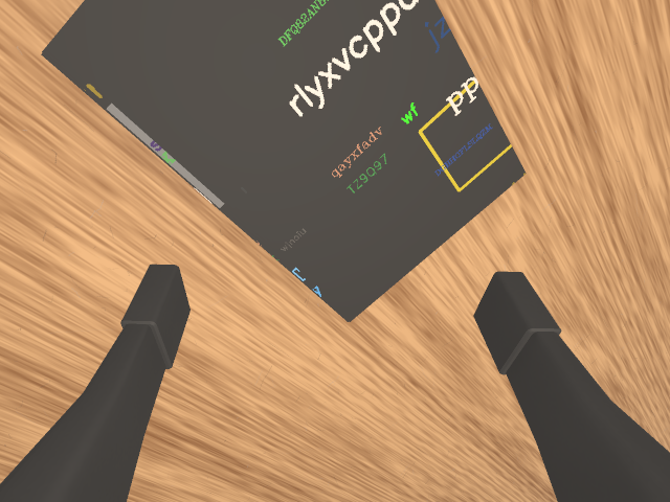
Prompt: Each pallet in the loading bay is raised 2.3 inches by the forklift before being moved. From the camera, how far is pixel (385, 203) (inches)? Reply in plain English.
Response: The depth at pixel (385, 203) is 6.9 inches.

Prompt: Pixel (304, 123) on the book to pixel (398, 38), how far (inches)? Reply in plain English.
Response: Pixel (304, 123) on the book and pixel (398, 38) are 1.9 inches apart.

